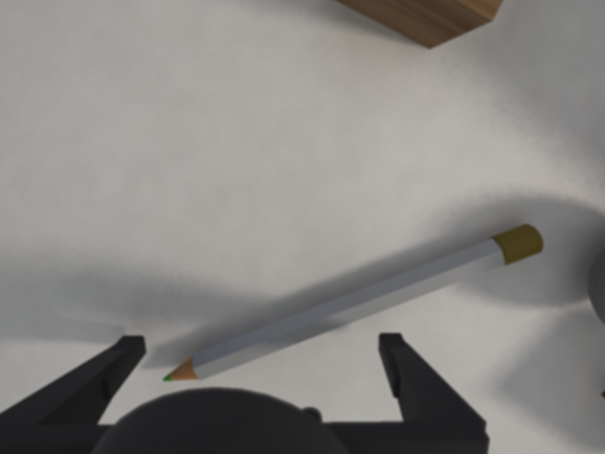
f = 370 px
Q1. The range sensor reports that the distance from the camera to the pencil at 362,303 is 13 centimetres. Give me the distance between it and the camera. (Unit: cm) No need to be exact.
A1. 13 centimetres

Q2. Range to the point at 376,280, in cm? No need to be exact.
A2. 14 centimetres

